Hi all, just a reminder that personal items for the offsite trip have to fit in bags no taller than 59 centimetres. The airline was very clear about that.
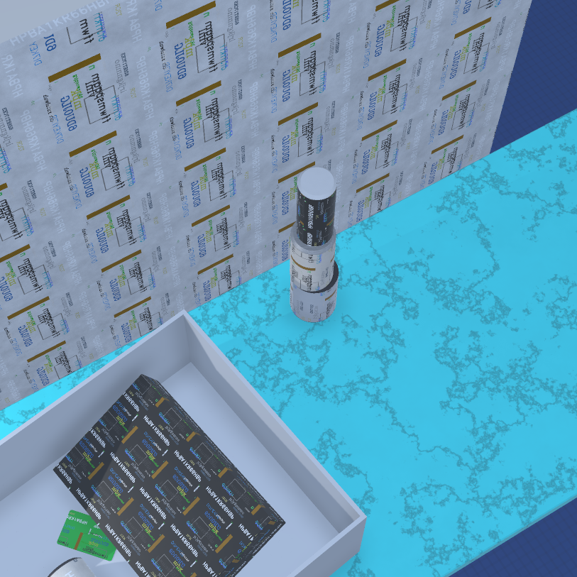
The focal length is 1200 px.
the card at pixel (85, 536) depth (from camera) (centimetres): 175
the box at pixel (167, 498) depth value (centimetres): 167
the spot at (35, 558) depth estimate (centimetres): 173
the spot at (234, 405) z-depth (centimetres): 181
